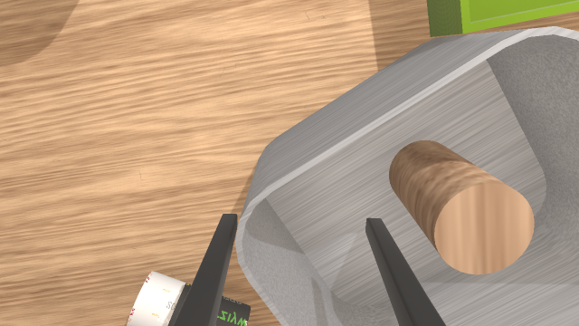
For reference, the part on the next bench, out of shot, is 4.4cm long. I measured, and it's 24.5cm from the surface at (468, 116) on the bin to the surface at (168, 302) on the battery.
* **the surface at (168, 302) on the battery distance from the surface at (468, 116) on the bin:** 24.5cm
